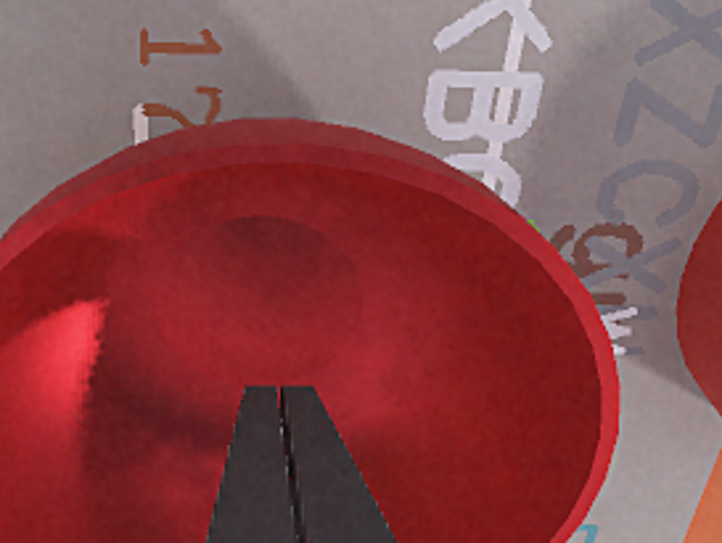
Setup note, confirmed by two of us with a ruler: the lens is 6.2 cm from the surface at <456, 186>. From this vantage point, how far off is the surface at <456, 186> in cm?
6.2 cm
